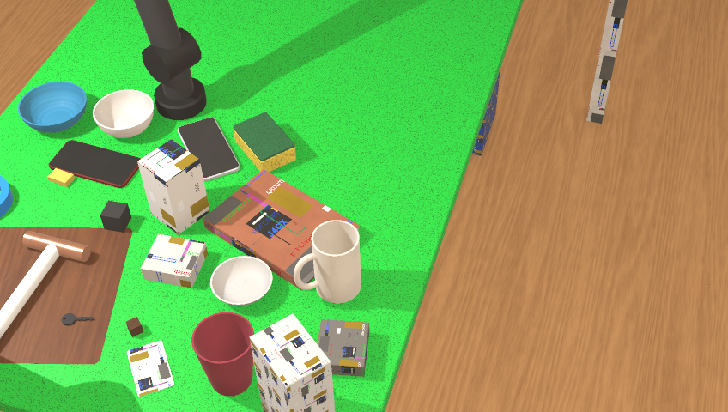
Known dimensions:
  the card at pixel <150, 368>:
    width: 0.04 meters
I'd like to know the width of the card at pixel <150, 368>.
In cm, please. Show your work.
Real size ≈ 4.0 cm, as given
Answer: 4.0 cm
